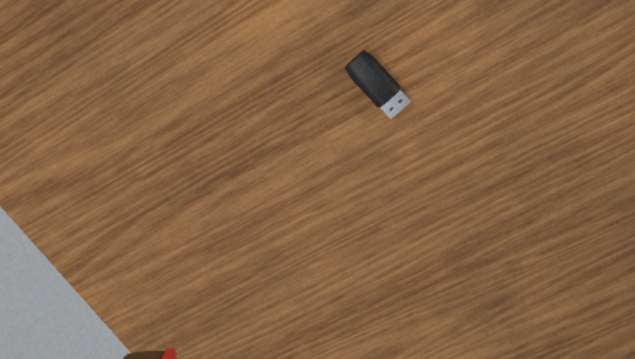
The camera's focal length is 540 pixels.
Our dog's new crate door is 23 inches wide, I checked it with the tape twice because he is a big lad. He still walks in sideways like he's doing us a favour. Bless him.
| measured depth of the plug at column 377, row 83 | 11 inches. |
